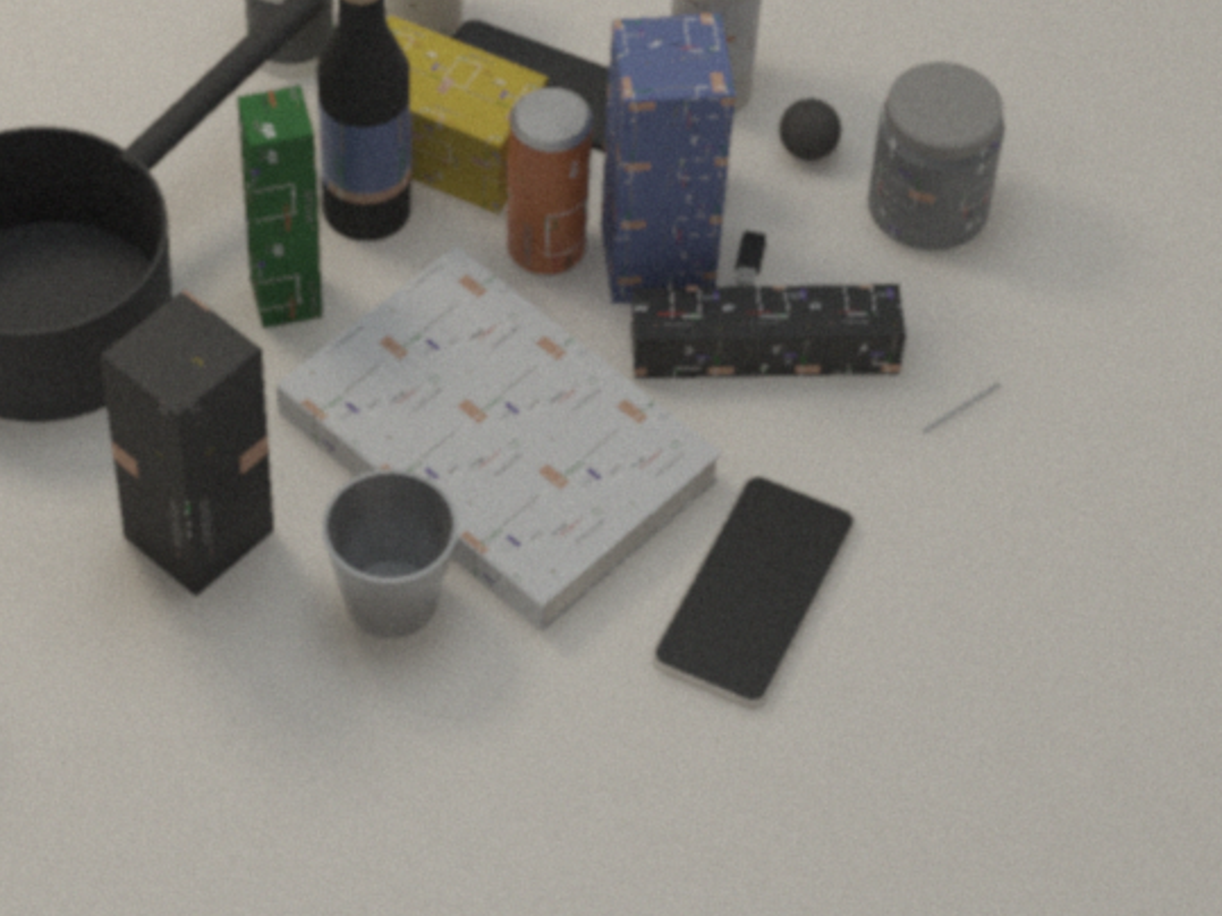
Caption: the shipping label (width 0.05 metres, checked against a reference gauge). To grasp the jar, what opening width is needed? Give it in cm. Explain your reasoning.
Depth ≈ 217.8 cm
Edges: (877, 146), (995, 166)
Size in the image = sqrt((995 - 877)^2 + (166 - 146)^2) = 120 px
Focal length ≈ 3360 px
Physical size = depth * size in the image / focal length = 217.8 * 120 / 3360 = 7.8 cm
